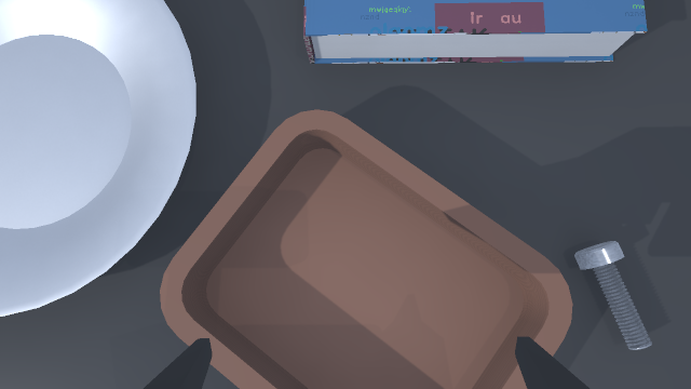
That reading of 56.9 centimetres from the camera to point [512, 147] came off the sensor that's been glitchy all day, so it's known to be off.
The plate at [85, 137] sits 18.5 centimetres from the camera.
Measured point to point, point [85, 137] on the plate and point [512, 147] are 17.6 centimetres apart.
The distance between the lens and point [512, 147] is 18.1 centimetres.
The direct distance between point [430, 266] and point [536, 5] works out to 10.5 centimetres.
